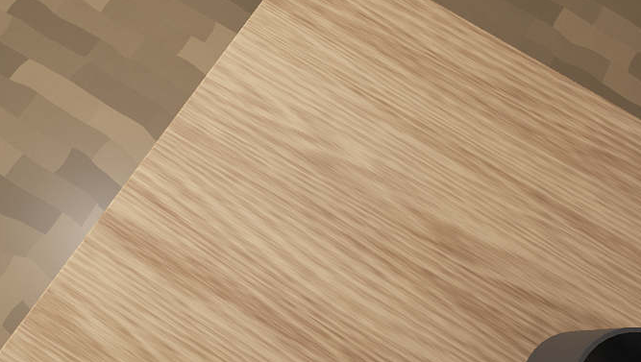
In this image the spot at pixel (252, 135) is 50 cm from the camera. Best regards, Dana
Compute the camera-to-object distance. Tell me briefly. 50 cm from the camera.
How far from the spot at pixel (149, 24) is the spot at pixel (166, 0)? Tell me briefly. Straight line: 6.7 cm.
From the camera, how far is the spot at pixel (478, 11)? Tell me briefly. 135.6 cm.
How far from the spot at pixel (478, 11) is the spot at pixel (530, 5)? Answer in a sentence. I get 12 cm.
